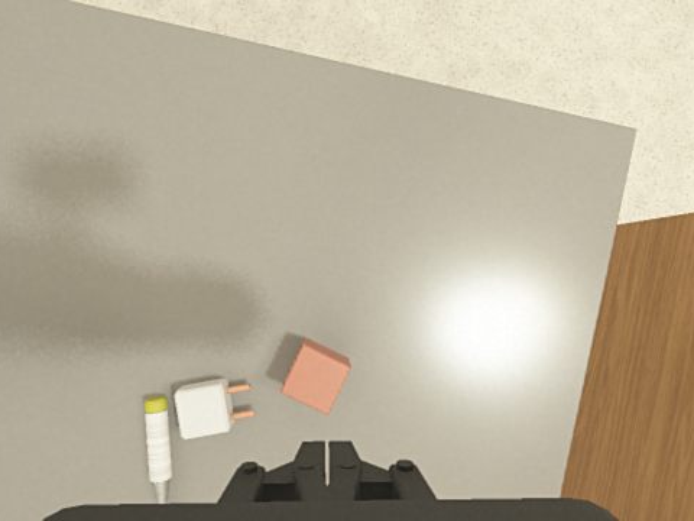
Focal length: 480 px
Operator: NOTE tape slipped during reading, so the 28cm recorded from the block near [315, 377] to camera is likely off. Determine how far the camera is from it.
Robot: About 32.5cm.
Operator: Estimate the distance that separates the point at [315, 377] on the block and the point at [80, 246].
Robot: About 20.2cm.
